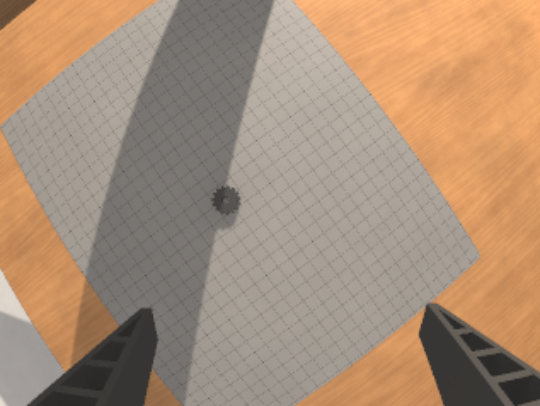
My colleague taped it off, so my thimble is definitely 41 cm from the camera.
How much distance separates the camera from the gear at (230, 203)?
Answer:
About 32.1 cm
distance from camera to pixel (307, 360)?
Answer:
About 32.5 cm
